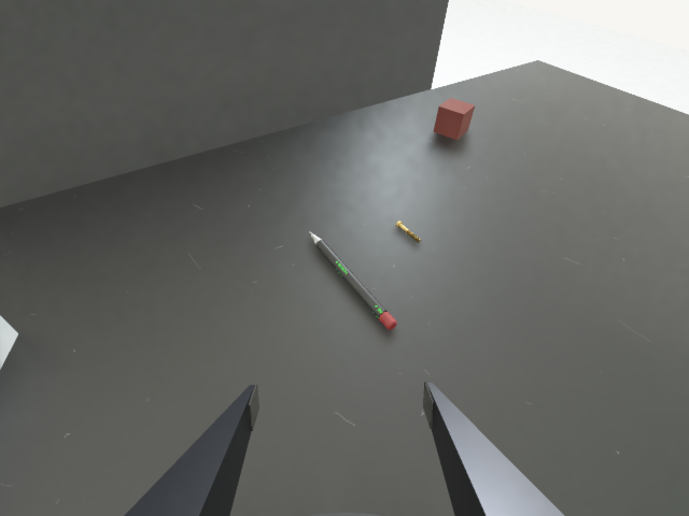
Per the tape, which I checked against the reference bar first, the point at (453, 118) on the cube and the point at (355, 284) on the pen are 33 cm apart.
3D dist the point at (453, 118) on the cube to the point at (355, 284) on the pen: 33 cm
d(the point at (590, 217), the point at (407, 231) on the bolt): 22 cm
